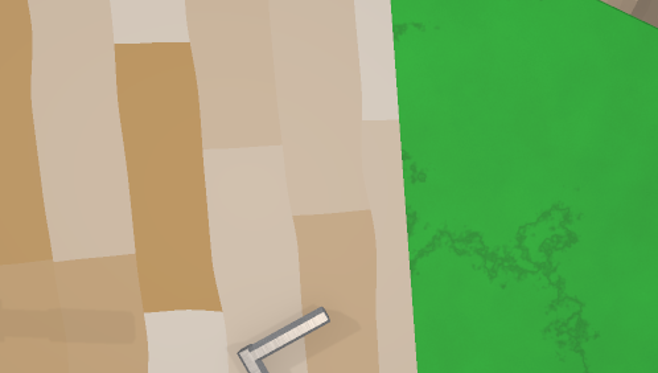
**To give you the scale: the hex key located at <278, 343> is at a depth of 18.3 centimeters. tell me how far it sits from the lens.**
18.3 centimeters

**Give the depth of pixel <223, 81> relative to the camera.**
19.2 centimeters

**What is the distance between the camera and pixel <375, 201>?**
19.2 centimeters

